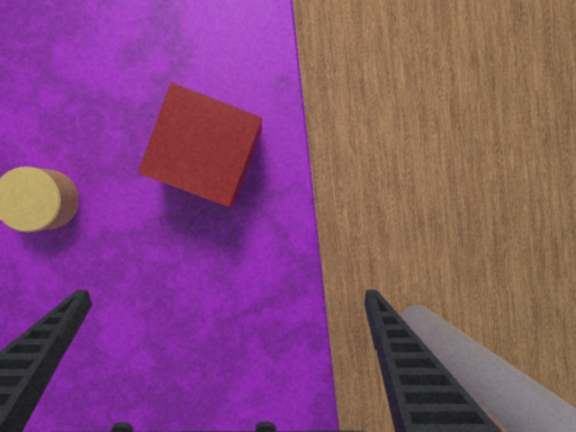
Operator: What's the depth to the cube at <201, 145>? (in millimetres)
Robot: 240mm.
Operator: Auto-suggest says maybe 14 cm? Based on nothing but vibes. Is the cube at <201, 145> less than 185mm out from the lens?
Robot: No.
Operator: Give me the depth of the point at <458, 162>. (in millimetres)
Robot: 1083mm.
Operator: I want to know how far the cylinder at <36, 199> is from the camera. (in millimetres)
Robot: 261mm.
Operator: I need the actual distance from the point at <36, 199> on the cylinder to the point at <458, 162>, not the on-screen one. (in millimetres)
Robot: 1024mm.
